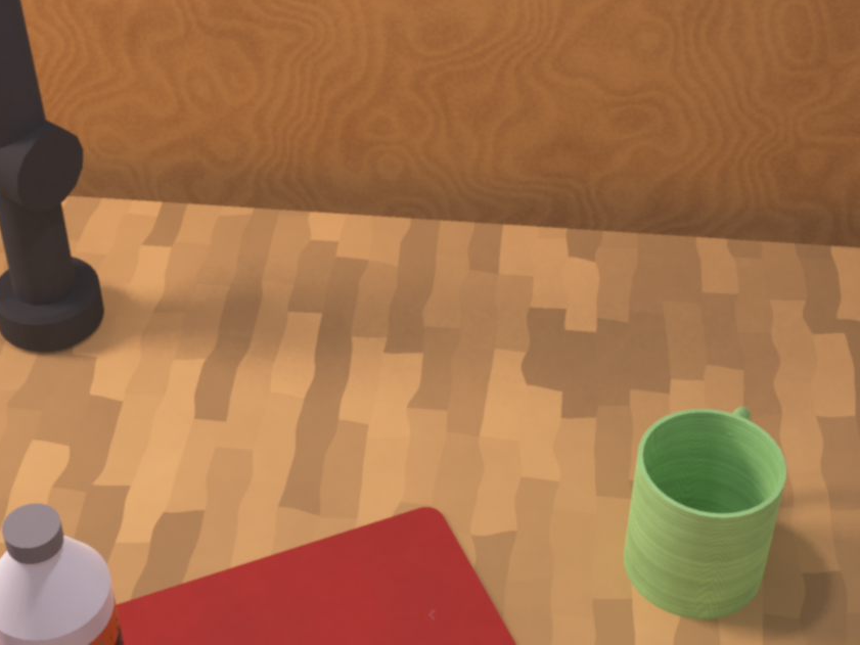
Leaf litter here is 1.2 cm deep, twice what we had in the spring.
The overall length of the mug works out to 12.8 cm.
